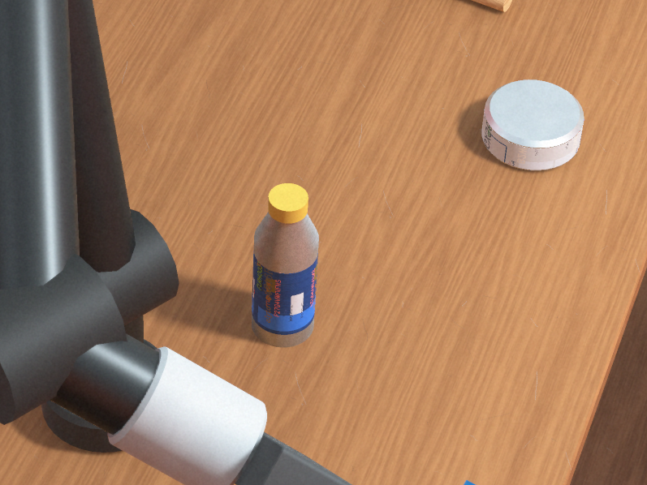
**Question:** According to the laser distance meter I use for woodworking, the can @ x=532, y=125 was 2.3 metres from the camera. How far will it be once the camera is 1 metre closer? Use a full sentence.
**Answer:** Going by the figure you gave, it's 1.3 metres.

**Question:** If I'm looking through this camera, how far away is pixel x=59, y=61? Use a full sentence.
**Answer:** The range from the camera to pixel x=59, y=61 is 1.7 metres.

